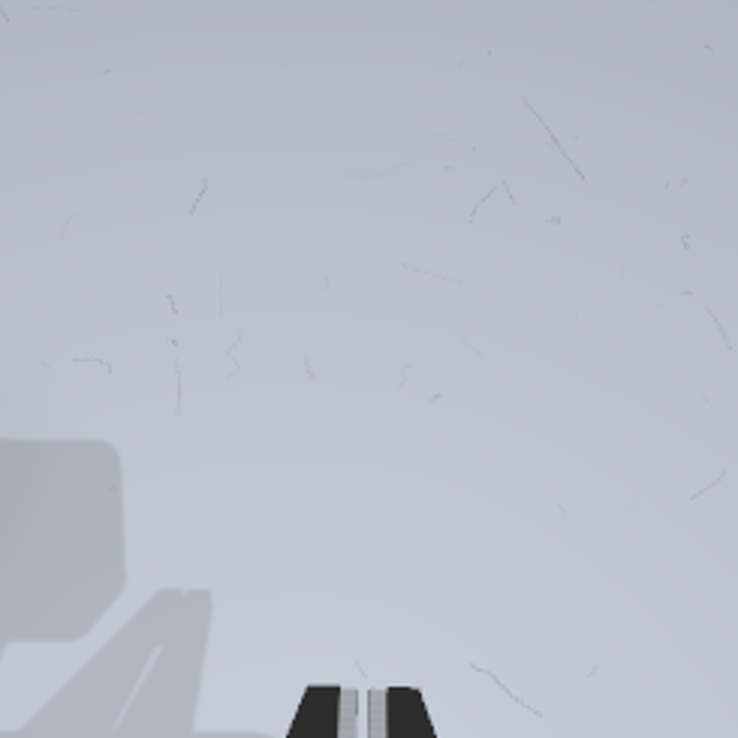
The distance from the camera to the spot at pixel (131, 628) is 9.3 inches.
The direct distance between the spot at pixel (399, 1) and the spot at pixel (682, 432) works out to 7.9 inches.
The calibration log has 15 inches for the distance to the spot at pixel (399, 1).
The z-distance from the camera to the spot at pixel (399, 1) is 15 inches.
